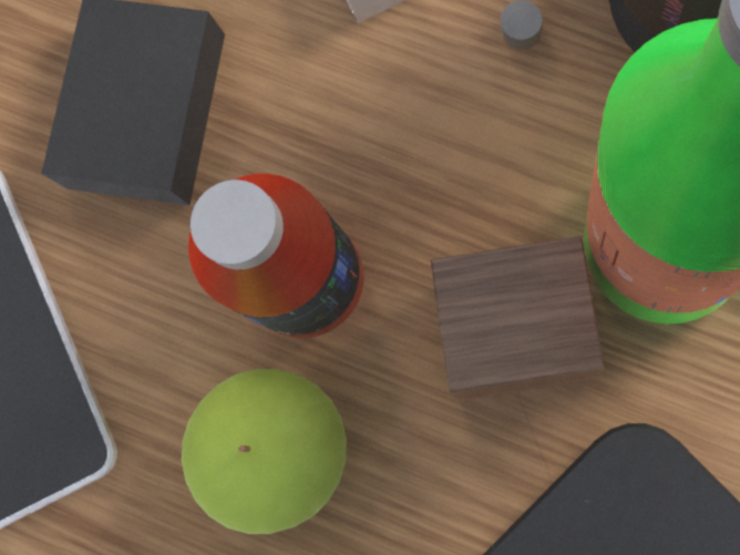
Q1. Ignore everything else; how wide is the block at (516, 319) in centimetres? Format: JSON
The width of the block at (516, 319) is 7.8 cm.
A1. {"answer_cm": 7.8}

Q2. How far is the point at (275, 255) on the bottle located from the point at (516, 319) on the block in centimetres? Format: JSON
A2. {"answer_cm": 13}

